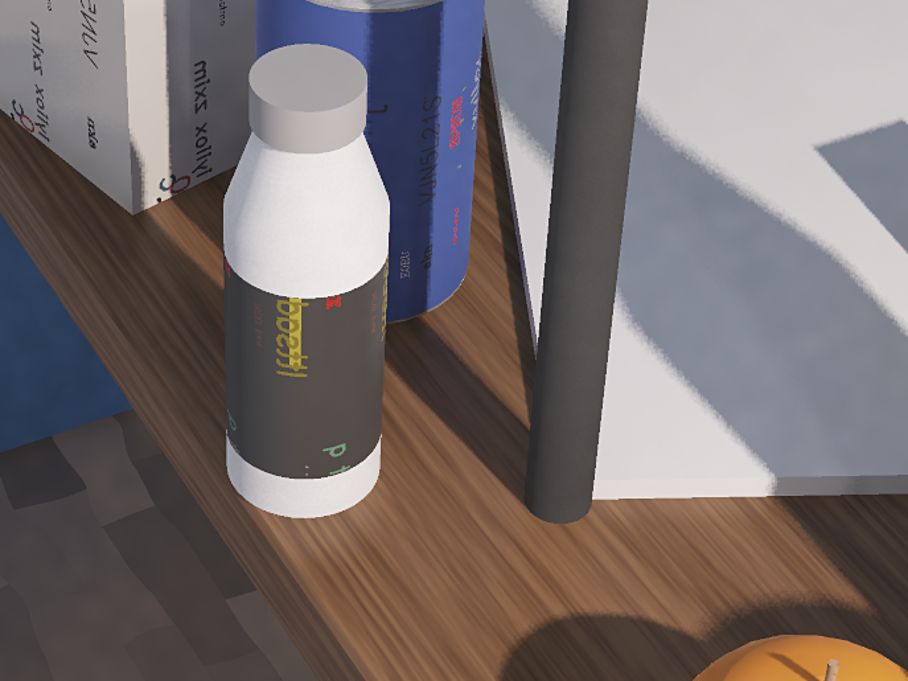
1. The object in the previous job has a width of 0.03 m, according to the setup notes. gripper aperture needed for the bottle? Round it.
0.04 m
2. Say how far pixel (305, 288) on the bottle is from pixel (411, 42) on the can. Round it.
0.09 m
